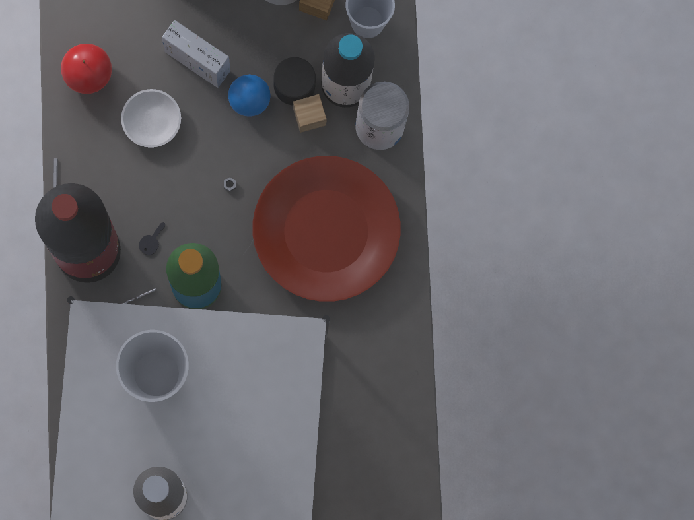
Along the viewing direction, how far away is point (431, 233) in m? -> 3.6
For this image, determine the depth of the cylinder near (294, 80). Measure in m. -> 2.78
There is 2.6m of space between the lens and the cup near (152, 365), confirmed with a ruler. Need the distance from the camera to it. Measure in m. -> 2.6
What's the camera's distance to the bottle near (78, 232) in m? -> 2.54
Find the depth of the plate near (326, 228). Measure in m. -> 2.82
